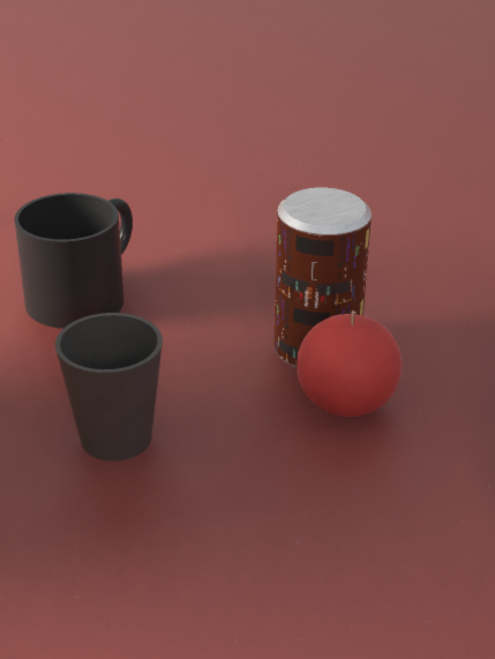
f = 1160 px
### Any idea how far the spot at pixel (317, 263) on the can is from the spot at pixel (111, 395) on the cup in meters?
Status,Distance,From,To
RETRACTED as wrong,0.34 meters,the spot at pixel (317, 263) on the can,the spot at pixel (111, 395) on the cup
0.175

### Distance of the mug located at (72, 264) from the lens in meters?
0.876

